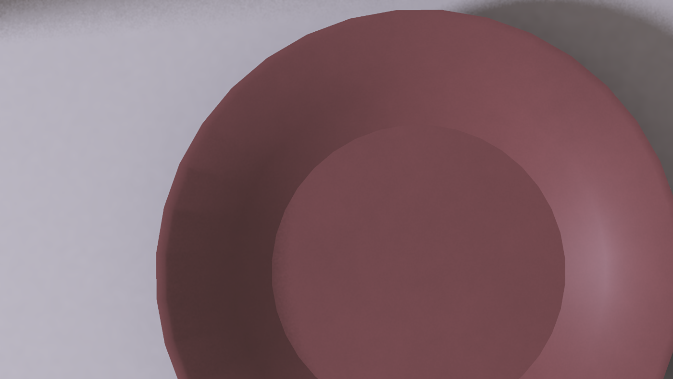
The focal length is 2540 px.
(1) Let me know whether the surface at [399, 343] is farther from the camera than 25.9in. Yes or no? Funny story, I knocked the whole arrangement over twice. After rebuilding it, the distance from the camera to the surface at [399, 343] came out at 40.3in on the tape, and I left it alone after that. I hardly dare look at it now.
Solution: yes
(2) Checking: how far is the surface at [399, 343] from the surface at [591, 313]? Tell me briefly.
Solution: A straight line from the surface at [399, 343] to the surface at [591, 313] would be 3.1in long.
